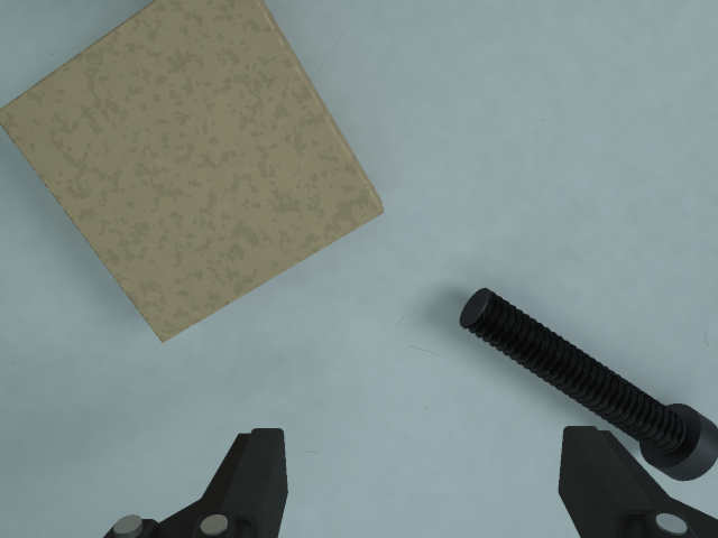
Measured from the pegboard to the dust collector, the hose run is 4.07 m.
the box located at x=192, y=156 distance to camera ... 0.15 m
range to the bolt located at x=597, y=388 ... 0.18 m
